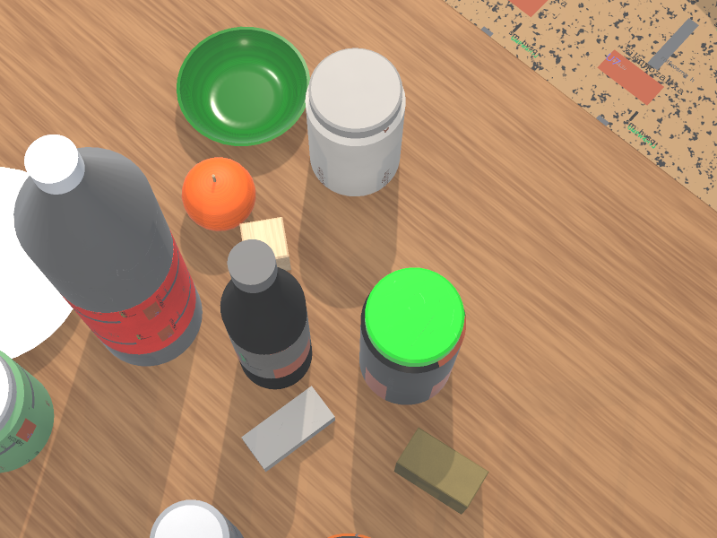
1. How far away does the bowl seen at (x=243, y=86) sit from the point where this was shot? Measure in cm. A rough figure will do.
96 cm
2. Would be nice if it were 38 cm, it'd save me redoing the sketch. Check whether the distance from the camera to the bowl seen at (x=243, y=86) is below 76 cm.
No
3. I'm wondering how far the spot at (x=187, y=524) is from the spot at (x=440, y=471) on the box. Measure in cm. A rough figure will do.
20 cm
